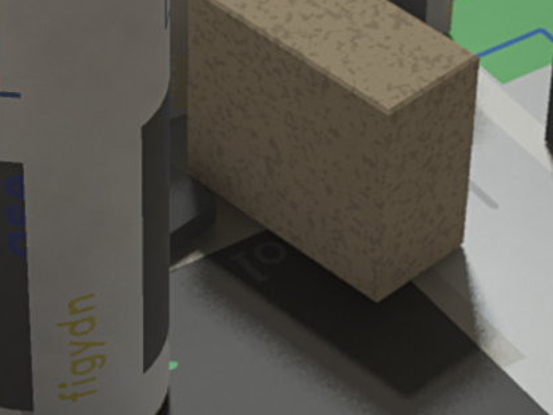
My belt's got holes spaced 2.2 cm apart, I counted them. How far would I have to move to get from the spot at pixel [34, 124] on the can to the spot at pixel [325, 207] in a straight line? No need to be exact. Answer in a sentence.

Going straight from the spot at pixel [34, 124] on the can to the spot at pixel [325, 207] covers 12 cm.

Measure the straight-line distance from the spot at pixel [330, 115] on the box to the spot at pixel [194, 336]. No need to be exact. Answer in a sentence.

Taking depth into account, the spot at pixel [330, 115] on the box and the spot at pixel [194, 336] are 6 cm apart.

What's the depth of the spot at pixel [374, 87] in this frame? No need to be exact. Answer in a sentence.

The distance from the camera to the spot at pixel [374, 87] is 63 cm.

